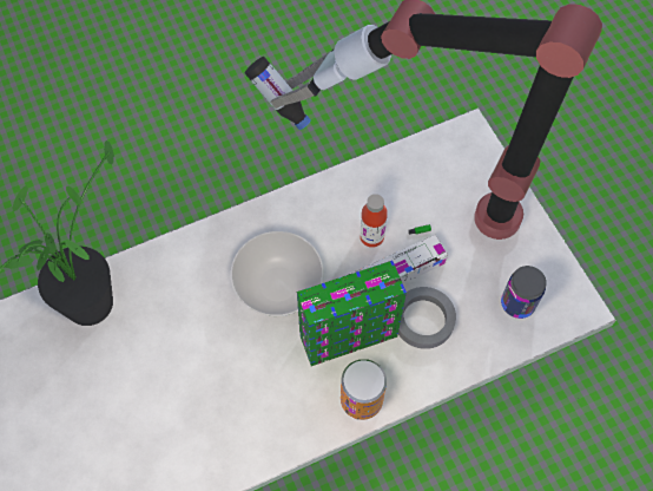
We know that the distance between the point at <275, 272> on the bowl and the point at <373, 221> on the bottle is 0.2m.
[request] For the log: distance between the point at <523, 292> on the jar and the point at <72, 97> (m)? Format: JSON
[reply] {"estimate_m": 1.7}
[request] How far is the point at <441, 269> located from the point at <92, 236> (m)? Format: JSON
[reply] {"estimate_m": 1.2}
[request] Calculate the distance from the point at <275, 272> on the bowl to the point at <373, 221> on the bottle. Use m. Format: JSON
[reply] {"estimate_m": 0.2}
